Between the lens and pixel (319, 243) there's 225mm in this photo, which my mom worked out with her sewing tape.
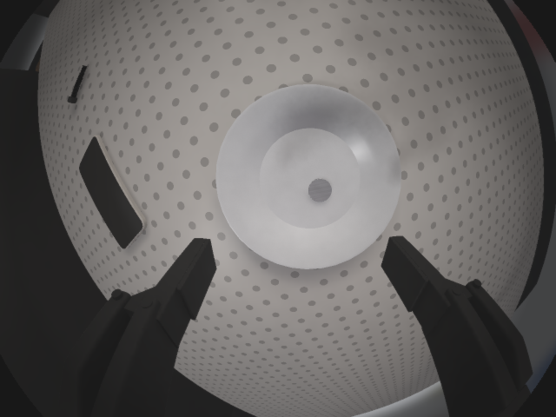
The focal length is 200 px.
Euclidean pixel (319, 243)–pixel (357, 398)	662mm
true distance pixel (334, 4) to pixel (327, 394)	858mm
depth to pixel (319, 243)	225mm
